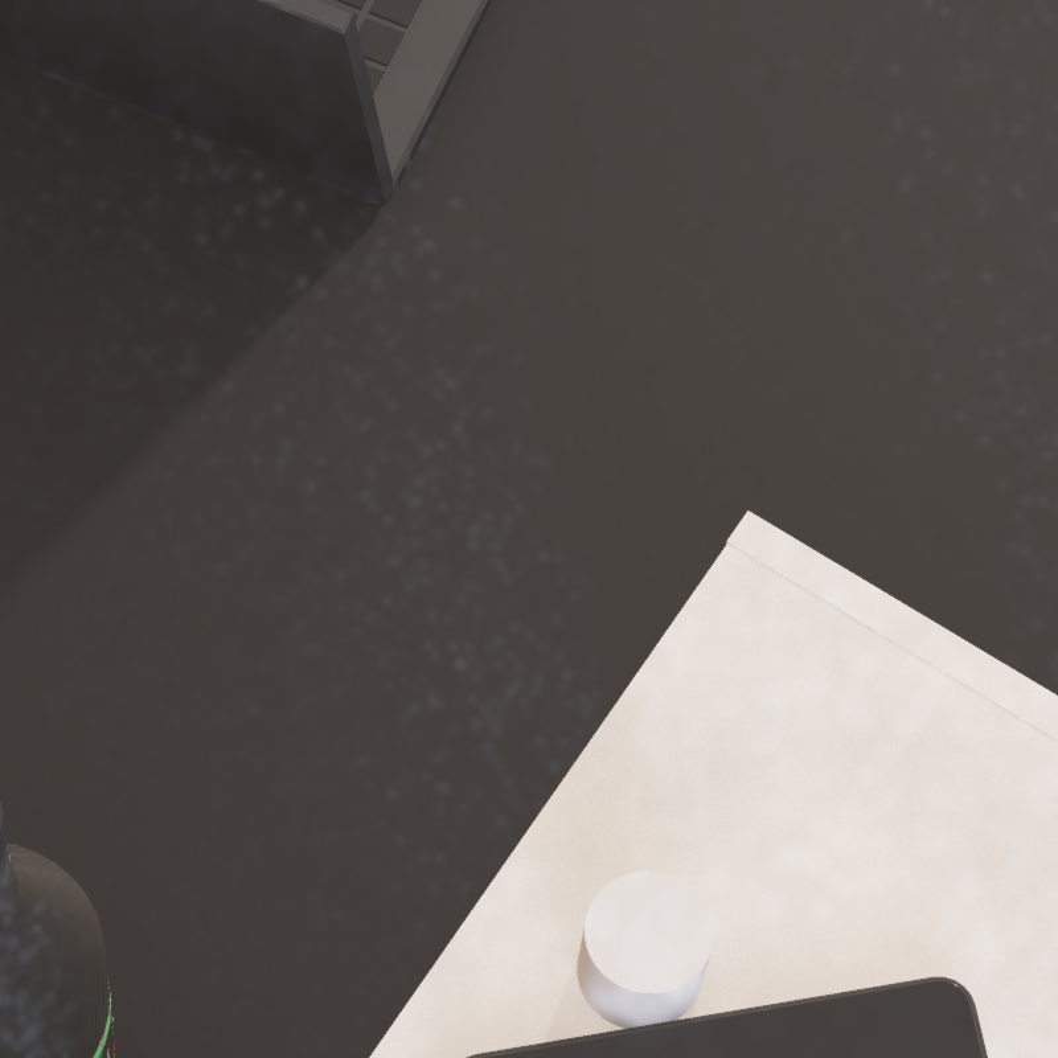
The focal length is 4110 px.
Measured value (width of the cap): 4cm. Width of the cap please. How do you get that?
True size = 4.0 cm (as stated)
There's nothing to calculate: the width is 4.0 cm.
